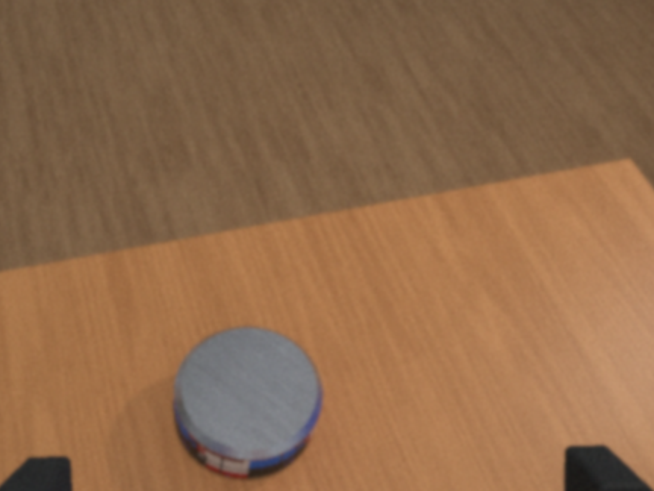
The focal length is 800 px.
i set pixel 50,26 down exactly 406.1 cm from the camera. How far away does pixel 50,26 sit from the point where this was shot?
406.1 cm
